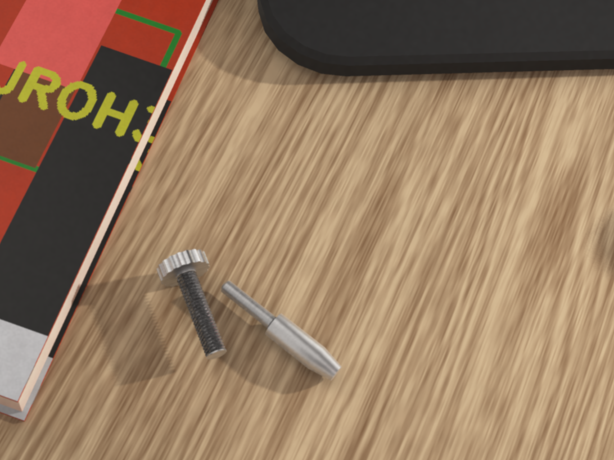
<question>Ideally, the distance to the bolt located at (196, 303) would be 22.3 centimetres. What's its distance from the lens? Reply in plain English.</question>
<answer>Along the camera's viewing axis, the bolt located at (196, 303) is 30.9 centimetres out.</answer>
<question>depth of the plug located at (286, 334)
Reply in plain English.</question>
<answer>The camera sees the plug located at (286, 334) at a depth of 31.1 centimetres.</answer>
